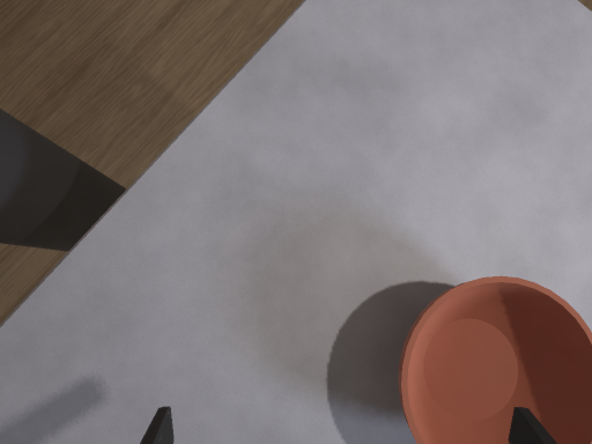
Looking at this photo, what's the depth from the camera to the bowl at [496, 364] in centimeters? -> 23 cm
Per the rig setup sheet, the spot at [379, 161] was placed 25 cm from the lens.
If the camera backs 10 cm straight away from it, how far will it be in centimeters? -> 35 cm
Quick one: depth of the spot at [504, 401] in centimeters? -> 23 cm
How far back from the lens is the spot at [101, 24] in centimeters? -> 112 cm
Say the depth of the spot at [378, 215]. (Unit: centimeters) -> 25 cm
